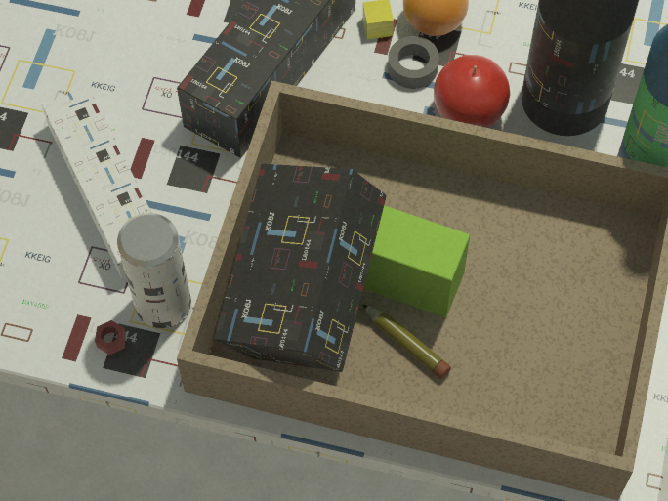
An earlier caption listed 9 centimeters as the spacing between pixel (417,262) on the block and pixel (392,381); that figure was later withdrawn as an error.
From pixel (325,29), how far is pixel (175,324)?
about 35 centimeters
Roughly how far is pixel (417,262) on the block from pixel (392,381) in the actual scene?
about 12 centimeters
